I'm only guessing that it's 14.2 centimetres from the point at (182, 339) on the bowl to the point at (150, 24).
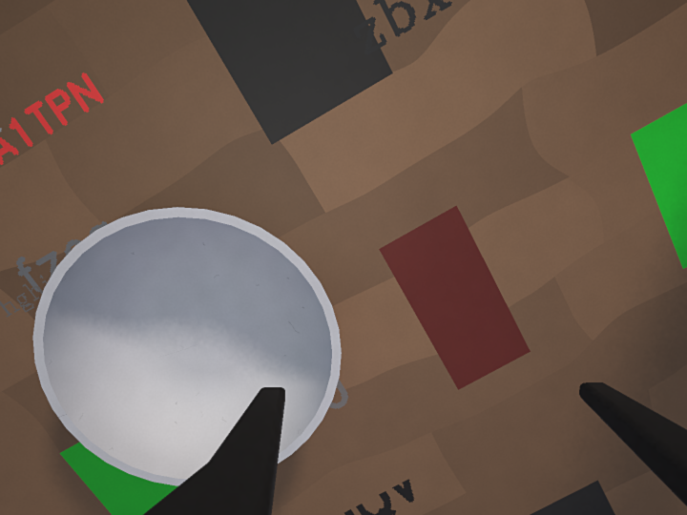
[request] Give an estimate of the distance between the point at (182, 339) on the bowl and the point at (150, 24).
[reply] 10.9 centimetres.
